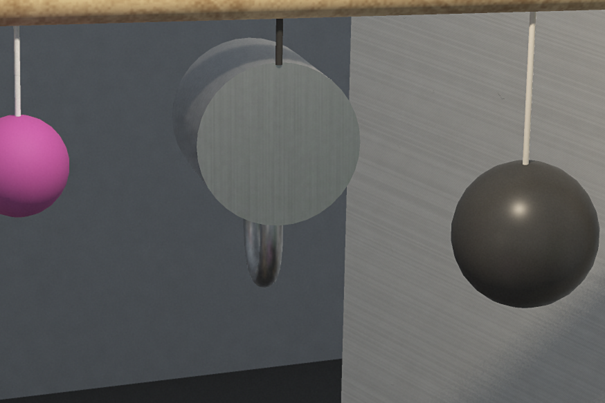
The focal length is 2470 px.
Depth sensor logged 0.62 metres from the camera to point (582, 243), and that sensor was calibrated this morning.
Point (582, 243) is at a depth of 0.62 metres.
